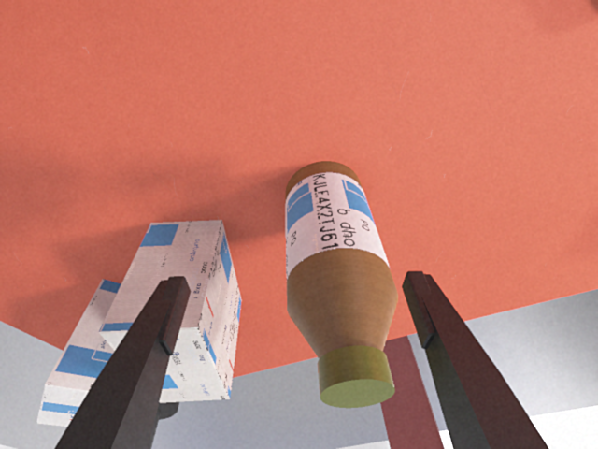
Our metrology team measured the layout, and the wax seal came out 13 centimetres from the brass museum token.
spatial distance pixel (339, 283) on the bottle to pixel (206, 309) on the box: 9 centimetres
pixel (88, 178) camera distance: 21 centimetres
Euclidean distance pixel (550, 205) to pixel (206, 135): 26 centimetres
